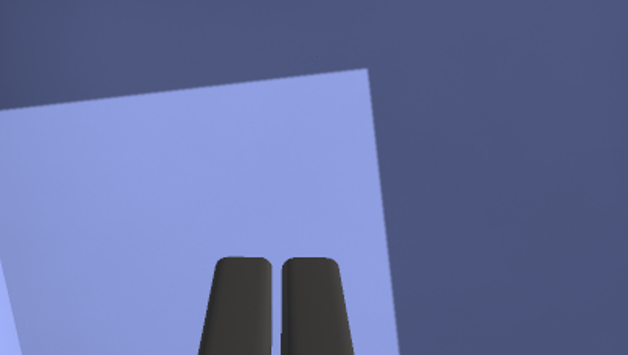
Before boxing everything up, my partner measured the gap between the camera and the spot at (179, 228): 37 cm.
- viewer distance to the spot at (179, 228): 37 cm
